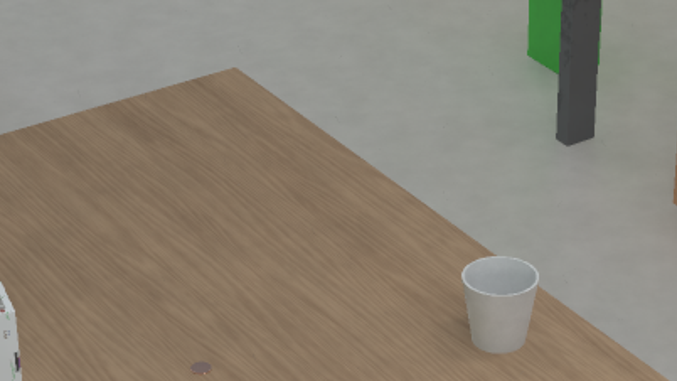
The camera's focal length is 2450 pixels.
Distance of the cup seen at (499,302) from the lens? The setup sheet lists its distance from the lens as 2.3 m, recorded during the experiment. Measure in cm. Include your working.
Distance from the camera ≈ 230.0 cm (from the question)
So the depth is 230.0 cm.
